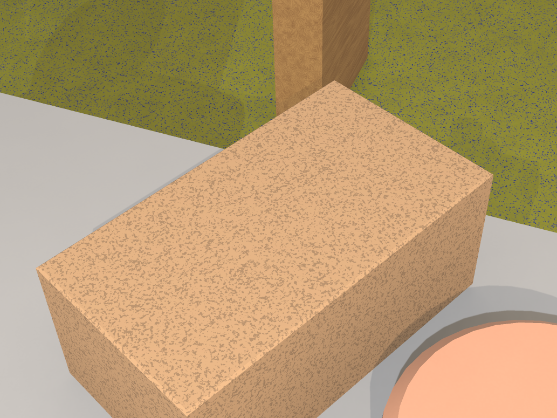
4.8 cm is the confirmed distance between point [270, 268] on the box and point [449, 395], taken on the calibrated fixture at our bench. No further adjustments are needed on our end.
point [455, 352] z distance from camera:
20.8 cm.
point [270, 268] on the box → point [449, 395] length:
4.8 cm.
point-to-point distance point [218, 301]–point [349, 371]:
4.6 cm.
